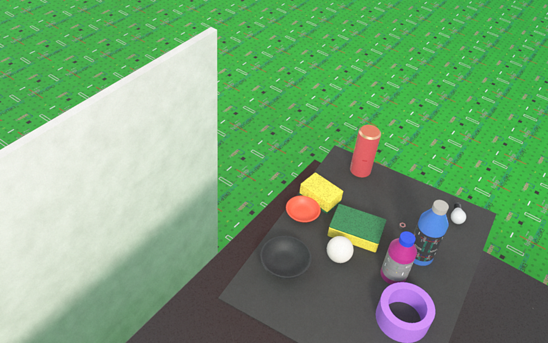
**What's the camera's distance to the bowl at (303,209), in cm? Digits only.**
128.6

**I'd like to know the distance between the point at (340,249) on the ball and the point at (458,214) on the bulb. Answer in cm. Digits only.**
31.7

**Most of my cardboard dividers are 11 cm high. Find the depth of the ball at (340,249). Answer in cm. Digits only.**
115.2

